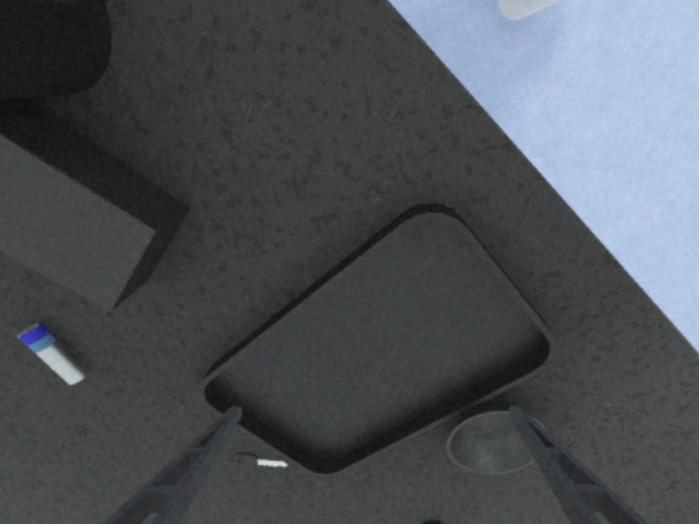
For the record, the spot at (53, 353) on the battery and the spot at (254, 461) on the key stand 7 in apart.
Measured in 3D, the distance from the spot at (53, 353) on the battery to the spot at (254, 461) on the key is 7 in.
